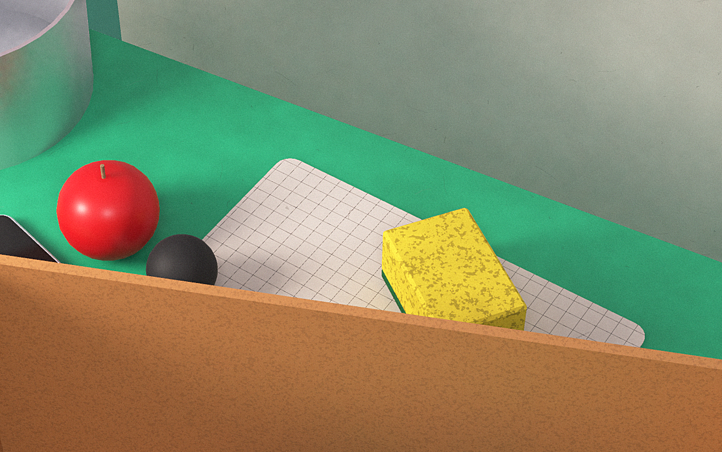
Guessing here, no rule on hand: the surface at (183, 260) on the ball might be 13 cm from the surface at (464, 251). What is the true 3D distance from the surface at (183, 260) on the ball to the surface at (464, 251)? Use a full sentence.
The distance from the surface at (183, 260) on the ball to the surface at (464, 251) is 16.6 cm.

